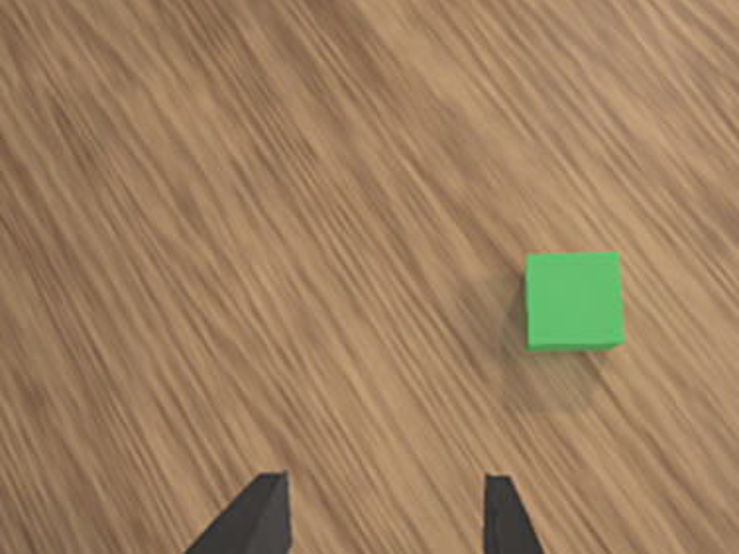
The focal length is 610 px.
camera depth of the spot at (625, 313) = 22.3 cm
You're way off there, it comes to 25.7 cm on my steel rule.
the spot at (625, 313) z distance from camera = 25.7 cm
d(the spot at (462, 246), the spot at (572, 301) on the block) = 6.7 cm
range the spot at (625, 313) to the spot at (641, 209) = 4.9 cm
